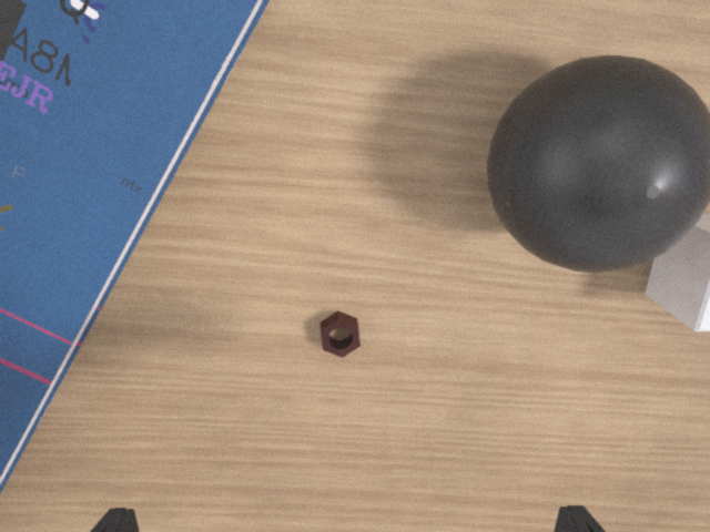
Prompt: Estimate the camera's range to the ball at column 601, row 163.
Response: Depth: 12.7 cm.

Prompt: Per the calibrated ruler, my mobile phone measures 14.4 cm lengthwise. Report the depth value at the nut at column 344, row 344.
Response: 19.6 cm from the camera.

